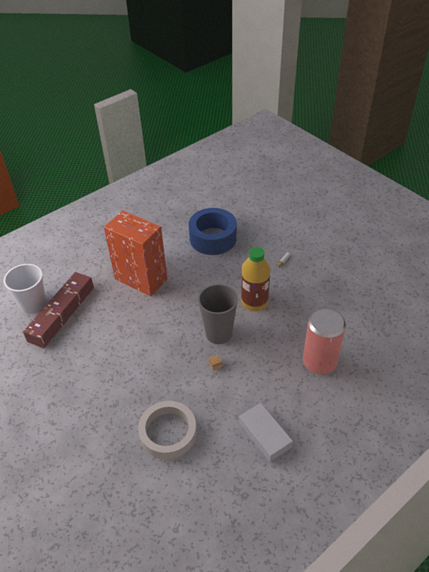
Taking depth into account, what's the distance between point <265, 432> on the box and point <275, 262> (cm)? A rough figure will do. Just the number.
44
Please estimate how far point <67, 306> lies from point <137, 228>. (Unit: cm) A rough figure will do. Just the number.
22
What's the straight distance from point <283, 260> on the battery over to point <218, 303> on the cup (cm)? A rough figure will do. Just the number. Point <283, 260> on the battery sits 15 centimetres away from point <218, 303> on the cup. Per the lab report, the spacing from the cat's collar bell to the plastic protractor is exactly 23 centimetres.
15
